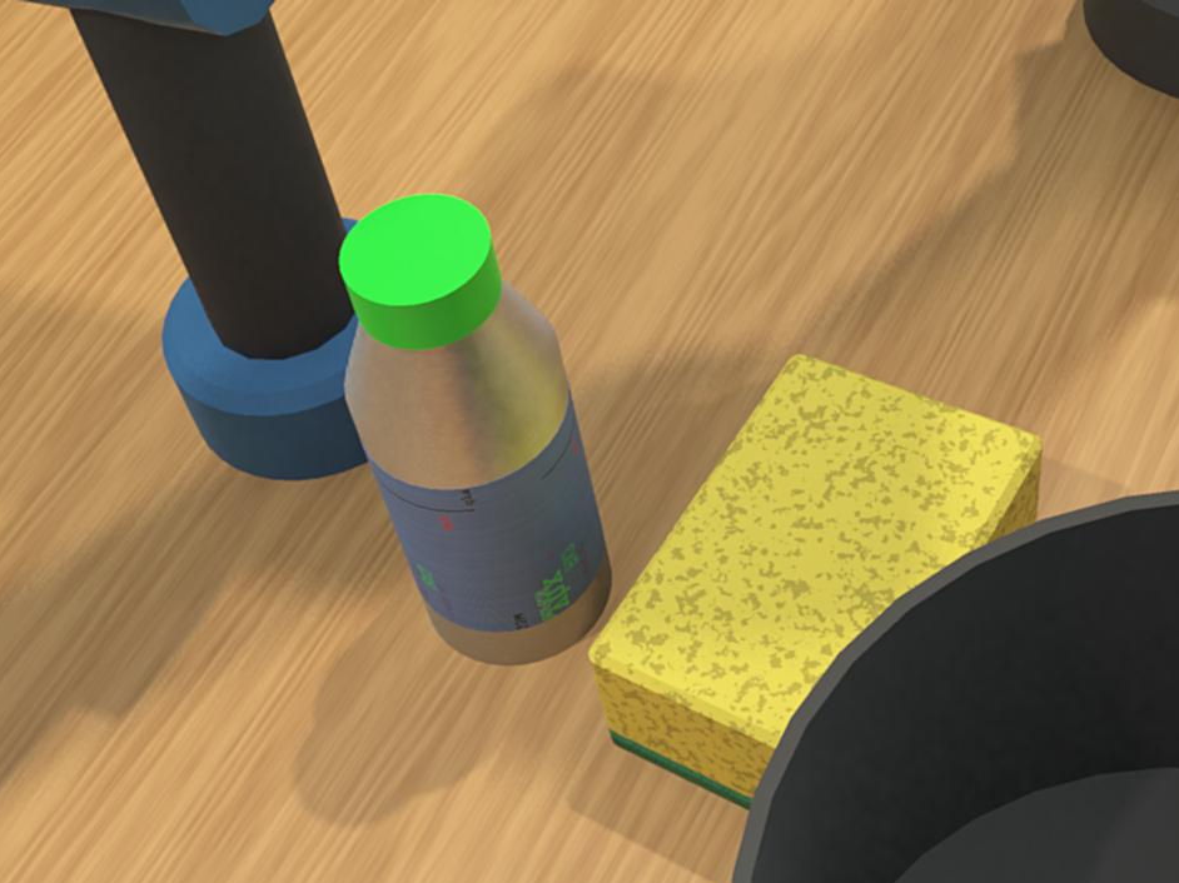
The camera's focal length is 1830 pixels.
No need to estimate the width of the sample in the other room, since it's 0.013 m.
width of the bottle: 0.04 m
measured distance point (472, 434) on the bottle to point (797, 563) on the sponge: 0.08 m
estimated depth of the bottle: 0.37 m
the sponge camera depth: 0.39 m
